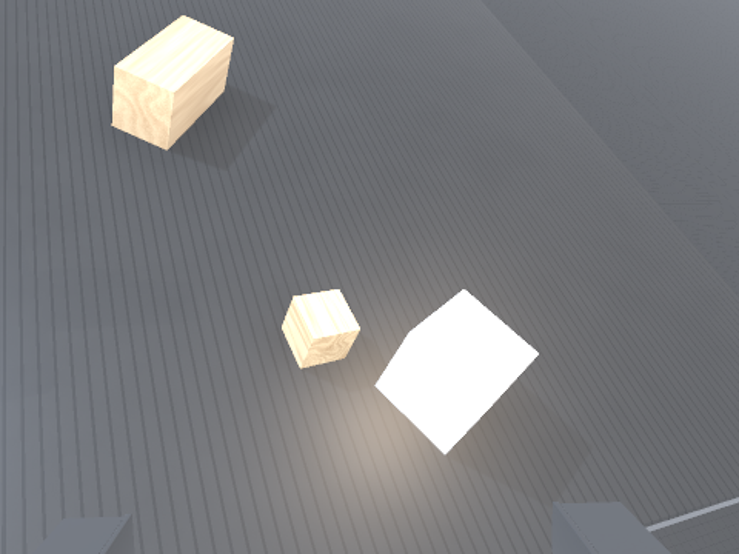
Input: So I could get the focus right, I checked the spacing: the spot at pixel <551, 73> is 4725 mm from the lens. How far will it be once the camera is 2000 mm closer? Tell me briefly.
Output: That would be 2725 mm.
